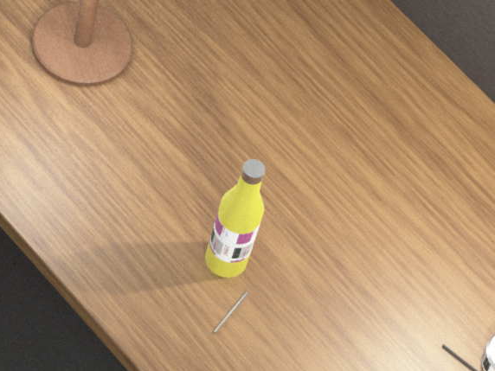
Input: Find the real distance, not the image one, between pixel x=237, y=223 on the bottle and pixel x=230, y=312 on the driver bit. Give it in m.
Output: 0.15 m.
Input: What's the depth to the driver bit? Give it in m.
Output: 3.16 m.
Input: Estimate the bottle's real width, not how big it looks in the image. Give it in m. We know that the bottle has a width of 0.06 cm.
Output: I think there's been a mix-up: it looks like 0.06 m, not 0.06 cm.
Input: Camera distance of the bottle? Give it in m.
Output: 3.08 m.
